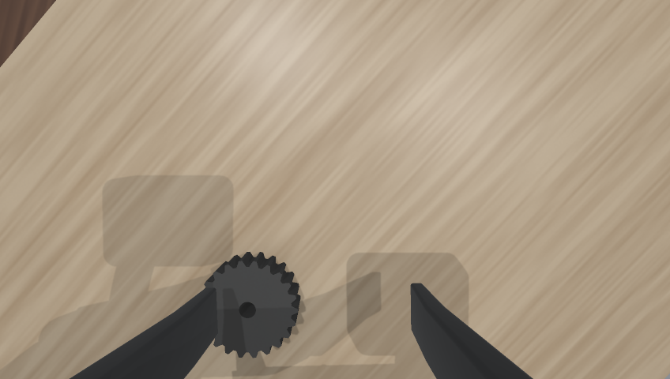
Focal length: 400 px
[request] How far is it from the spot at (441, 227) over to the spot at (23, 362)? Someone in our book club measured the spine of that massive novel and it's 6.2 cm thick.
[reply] A straight line from the spot at (441, 227) to the spot at (23, 362) would be 20.5 cm long.
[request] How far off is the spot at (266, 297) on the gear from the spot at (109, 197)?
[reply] The spot at (266, 297) on the gear and the spot at (109, 197) are 8.5 cm apart.
